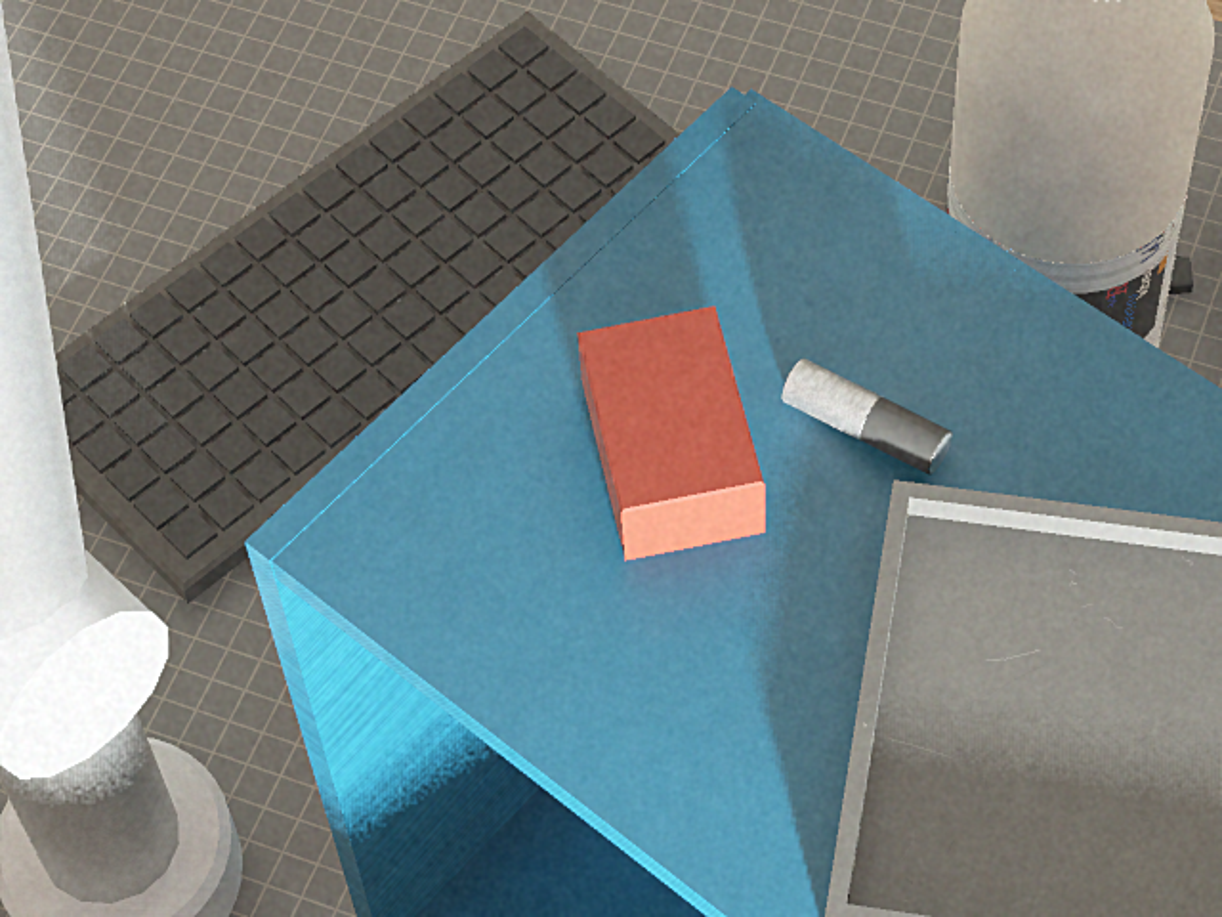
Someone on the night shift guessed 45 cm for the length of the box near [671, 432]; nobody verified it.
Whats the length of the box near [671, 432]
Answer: 6.8 cm
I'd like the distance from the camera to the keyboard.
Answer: 125.7 cm
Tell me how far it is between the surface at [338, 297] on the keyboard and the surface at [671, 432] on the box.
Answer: 43.8 cm
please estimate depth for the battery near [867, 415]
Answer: 86.1 cm
